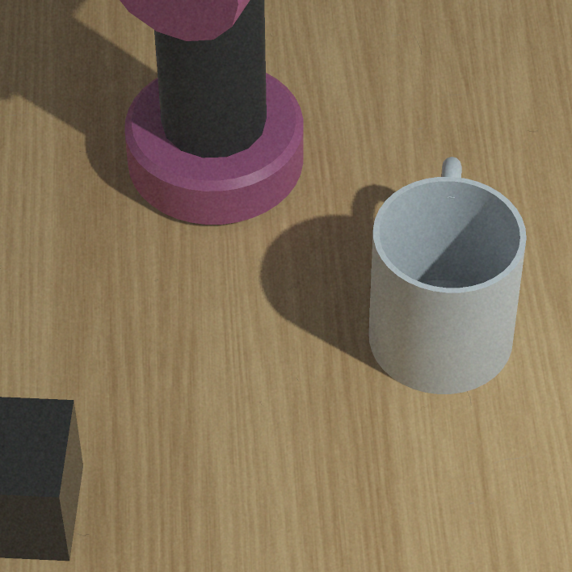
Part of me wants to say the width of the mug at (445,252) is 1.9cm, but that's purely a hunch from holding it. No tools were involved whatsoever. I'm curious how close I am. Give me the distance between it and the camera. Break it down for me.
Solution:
Physical size: about 7.3 cm
Edges: (371, 266), (520, 285)
Size in the image = sqrt((520 - 371)^2 + (285 - 266)^2) = 150 px
Focal length: about 2070 px
Distance from the camera = focal length * physical size / size in the image = 2070 * 7.3 / 150 = 100.7 cm
